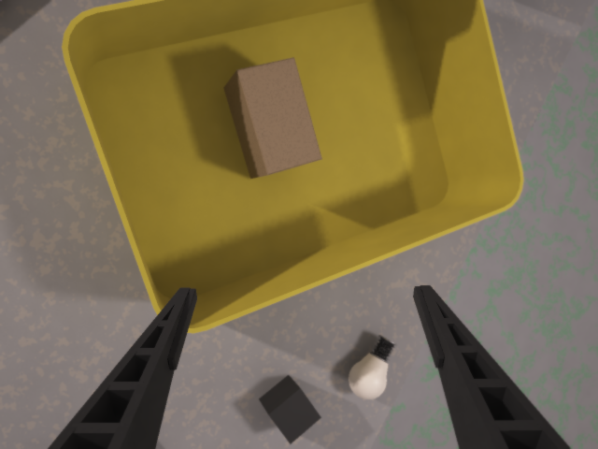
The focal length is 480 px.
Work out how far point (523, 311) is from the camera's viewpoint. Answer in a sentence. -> Along the camera's viewing axis, point (523, 311) is 130.8 cm out.
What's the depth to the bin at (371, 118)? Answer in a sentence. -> The scene depth at the bin at (371, 118) is 39 cm.
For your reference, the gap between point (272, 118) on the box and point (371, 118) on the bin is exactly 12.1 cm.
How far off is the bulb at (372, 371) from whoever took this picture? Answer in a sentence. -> In camera coordinates, the bulb at (372, 371) has a depth of 40.8 cm.
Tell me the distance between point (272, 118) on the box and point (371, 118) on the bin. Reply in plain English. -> Straight-line distance, point (272, 118) on the box to point (371, 118) on the bin: 12.1 cm.
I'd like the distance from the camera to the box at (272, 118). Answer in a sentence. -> Measured from the camera, the box at (272, 118) is 33.9 cm away.
